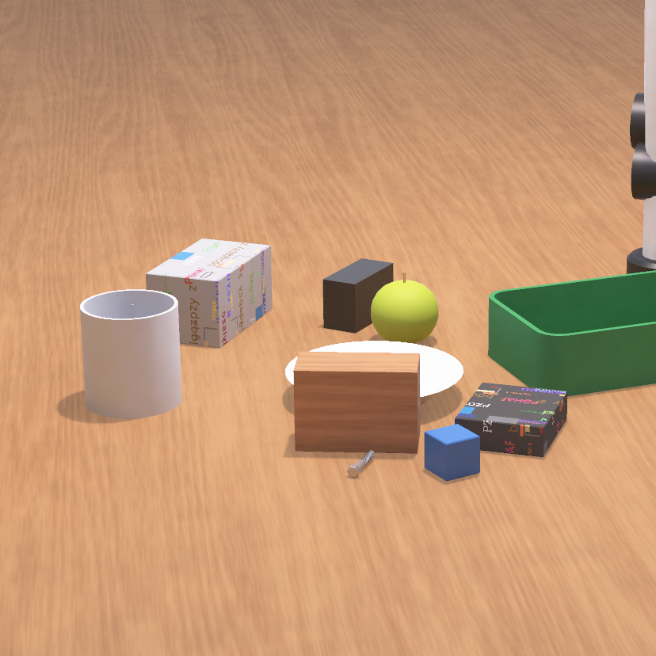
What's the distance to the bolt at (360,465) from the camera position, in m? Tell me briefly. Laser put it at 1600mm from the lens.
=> Based on your figure, 1.6 m.
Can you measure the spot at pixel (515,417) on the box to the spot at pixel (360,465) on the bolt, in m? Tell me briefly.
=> 0.14 m
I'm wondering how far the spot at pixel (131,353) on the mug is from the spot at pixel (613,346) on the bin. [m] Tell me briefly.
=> 0.42 m
